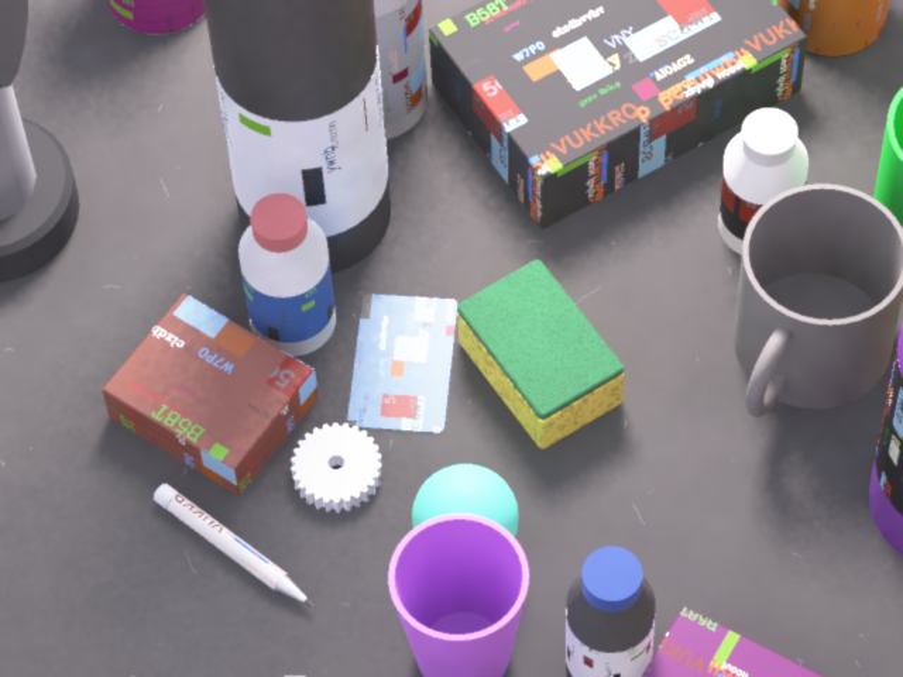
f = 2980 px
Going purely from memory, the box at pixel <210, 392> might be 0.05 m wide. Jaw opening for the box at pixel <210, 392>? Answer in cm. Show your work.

Distance from the camera: about 163.9 cm
Endpoints: (137, 347), (284, 437)
Size in pixels = sqrt((284 - 137)^2 + (437 - 347)^2) = 172 px
Physical size = distance from the camera * size in pixels / focal length = 163.9 * 172 / 2980 = 9.5 cm
